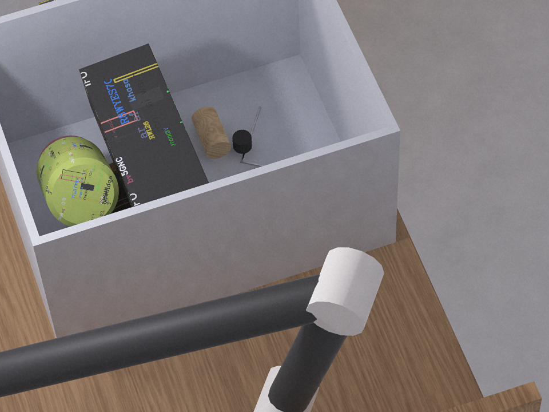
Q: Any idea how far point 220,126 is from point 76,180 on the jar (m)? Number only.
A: 0.28
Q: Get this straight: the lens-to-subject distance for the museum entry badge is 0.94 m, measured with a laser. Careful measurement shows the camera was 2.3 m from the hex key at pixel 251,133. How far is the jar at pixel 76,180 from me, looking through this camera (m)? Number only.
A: 2.04
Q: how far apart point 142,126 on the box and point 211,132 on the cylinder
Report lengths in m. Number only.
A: 0.2
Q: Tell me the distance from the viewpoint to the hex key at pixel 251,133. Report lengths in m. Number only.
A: 2.3
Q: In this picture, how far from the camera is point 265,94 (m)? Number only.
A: 2.34
